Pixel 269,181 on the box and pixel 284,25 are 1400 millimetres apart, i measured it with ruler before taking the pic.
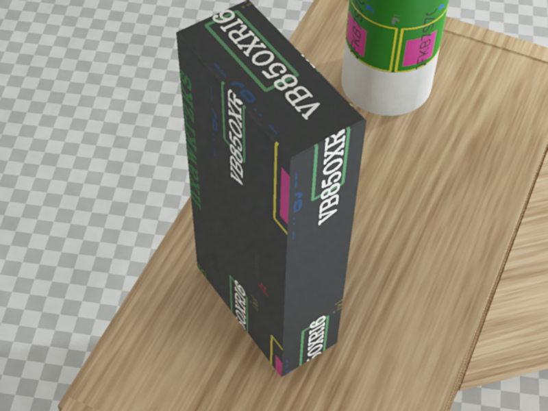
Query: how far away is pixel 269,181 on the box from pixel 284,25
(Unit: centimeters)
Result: 140
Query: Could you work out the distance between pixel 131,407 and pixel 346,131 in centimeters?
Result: 28.9
